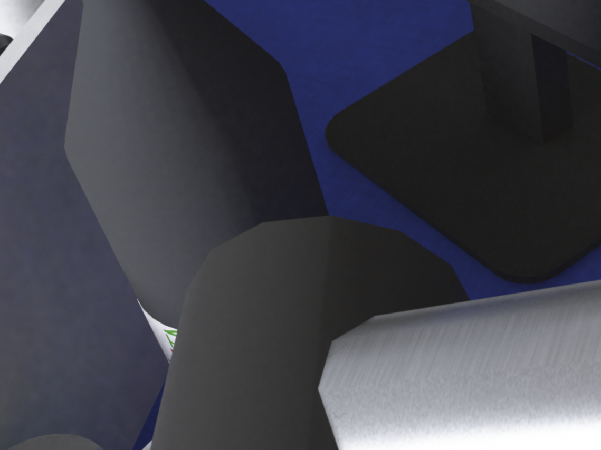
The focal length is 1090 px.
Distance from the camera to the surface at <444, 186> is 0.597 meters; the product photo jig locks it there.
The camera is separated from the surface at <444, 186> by 0.597 meters.
